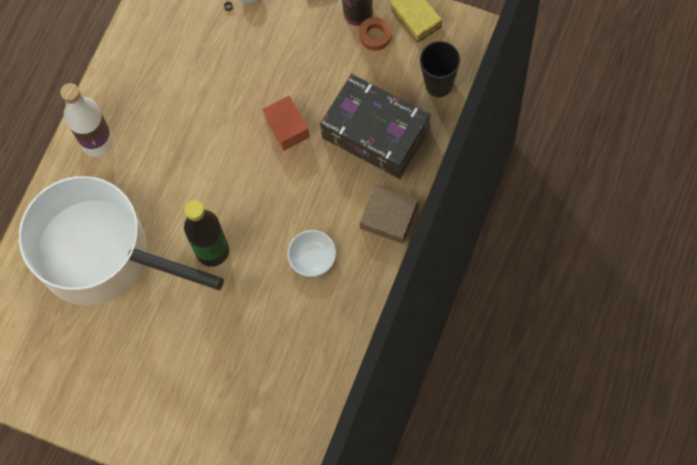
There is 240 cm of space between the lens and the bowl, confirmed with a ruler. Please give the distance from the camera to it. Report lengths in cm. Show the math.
Depth = 240.0 cm (from the question)
No estimate is needed, so the answer is 240.0 cm.
